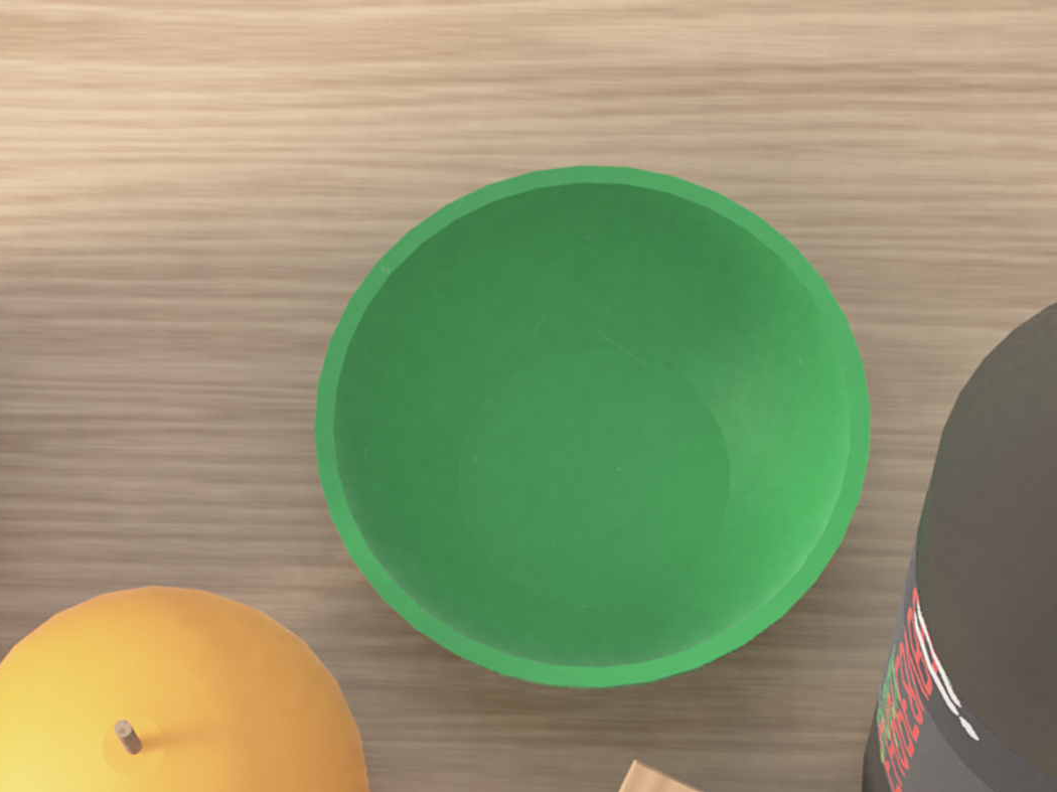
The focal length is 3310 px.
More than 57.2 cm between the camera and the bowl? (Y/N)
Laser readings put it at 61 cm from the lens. Y
